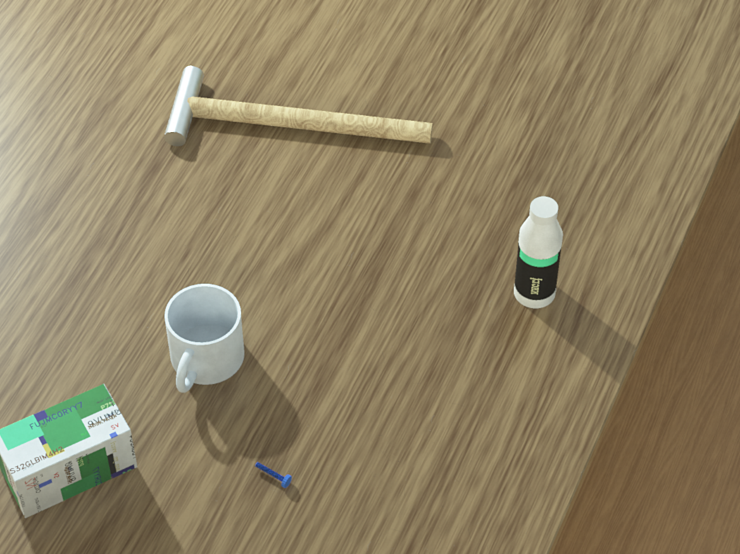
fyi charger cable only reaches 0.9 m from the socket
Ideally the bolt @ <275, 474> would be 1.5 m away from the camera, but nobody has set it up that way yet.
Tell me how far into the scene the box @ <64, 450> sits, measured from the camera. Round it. Roughly 2 m from the viewpoint.
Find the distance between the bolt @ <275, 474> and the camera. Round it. 2 m or so.
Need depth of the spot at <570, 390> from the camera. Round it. Close to 2.1 m.
